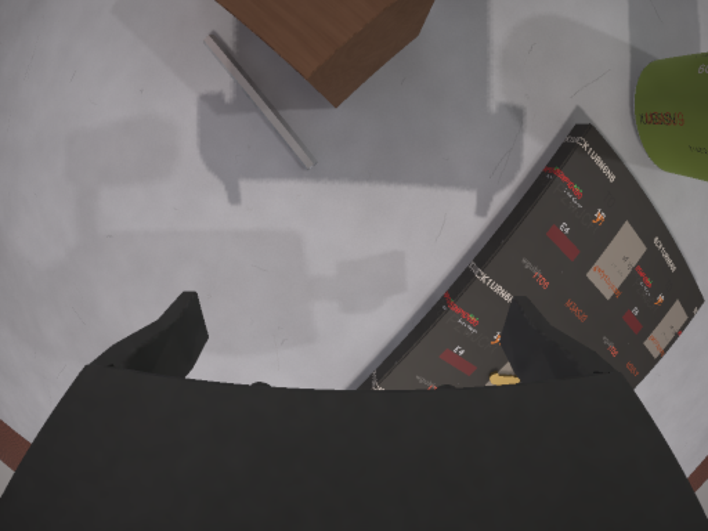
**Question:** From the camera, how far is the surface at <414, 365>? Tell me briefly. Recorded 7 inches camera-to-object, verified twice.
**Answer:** It's 7 inches.

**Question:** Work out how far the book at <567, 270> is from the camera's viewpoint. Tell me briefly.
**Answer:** The depth is 6 inches.

